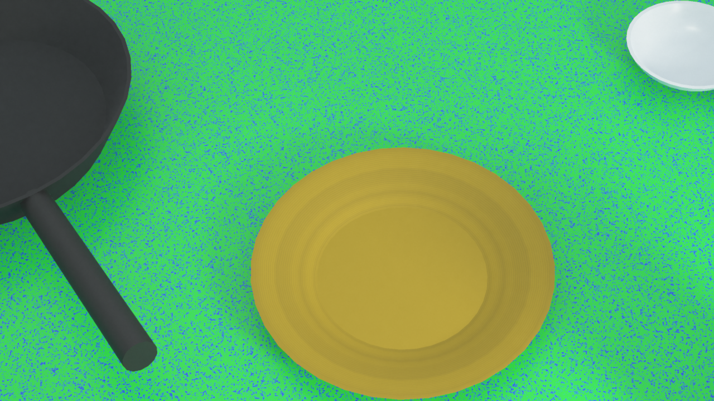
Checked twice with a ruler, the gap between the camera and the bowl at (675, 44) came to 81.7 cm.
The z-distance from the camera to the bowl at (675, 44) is 81.7 cm.
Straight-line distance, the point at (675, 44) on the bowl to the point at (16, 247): 49.2 cm.
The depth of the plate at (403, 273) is 69.9 cm.
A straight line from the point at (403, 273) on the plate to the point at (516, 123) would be 15.4 cm long.
